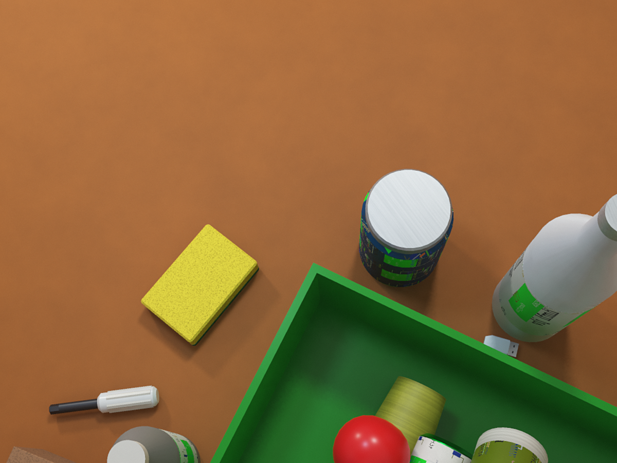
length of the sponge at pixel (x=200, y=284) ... 10.6 cm
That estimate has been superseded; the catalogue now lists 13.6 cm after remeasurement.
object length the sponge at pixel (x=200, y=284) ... 13.6 cm
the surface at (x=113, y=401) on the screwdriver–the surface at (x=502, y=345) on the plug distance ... 50.1 cm
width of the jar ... 10.5 cm
